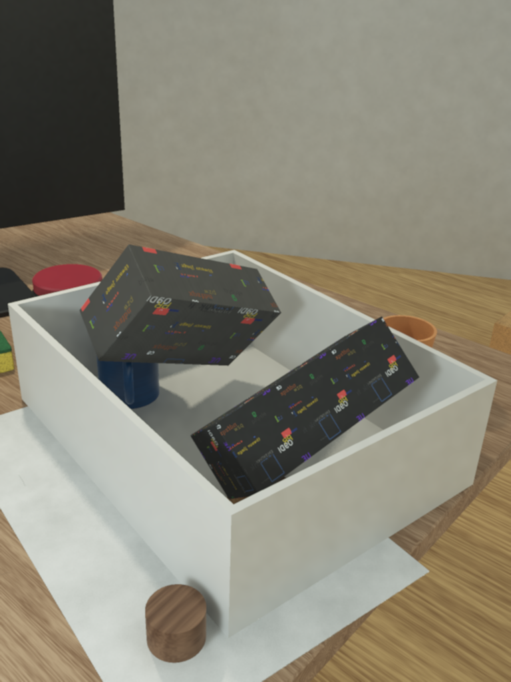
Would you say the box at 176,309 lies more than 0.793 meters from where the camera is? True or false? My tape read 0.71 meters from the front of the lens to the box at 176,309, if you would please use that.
False.
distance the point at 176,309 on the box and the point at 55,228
Roughly 0.833 meters.
